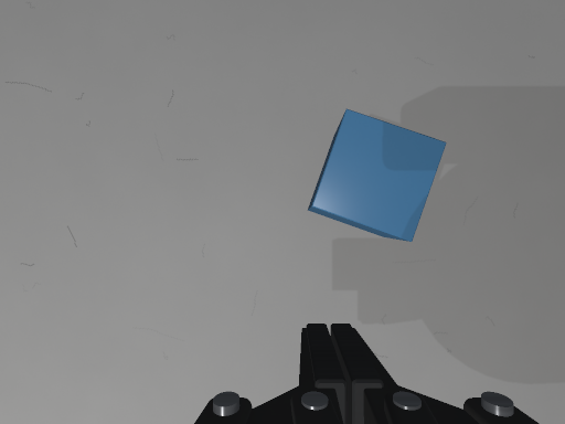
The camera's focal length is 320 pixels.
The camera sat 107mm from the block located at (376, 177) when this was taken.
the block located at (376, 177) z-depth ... 107mm
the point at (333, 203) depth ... 107mm
